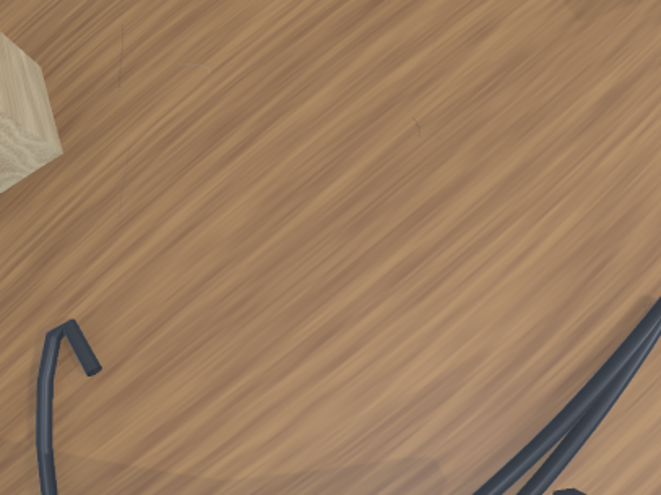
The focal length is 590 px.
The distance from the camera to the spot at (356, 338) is 14cm.
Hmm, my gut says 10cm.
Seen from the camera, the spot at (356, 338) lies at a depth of 14cm.
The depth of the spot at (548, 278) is 14cm.
